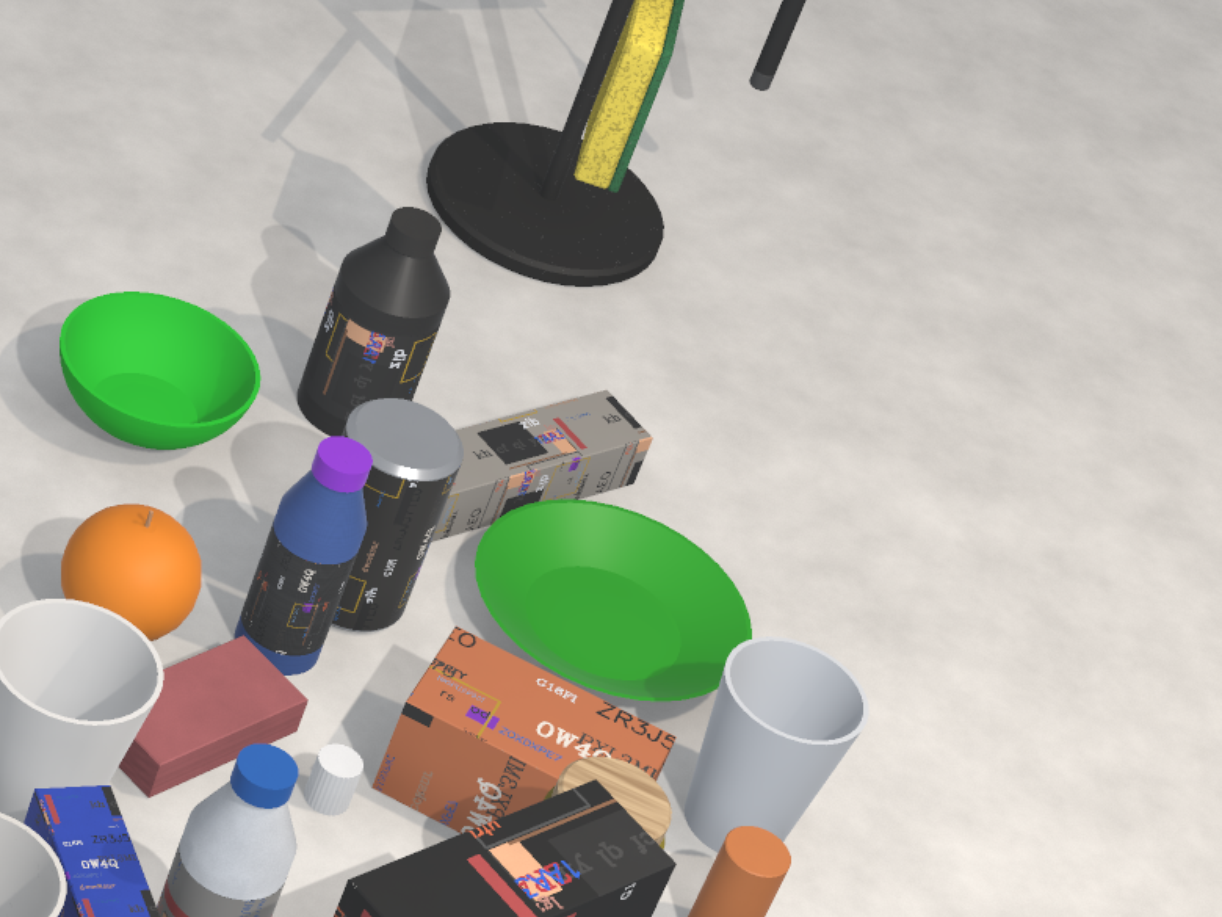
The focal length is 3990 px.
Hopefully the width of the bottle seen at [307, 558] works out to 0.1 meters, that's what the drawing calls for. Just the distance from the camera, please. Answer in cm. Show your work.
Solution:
Real size ≈ 4.7 cm
Endpoints: (268, 538), (351, 568)
Size in pixels = sqrt((351 - 268)^2 + (568 - 538)^2) = 88 px
Distance = focal length * real size / size in pixels = 3990 * 4.7 / 88 = 213.1 cm
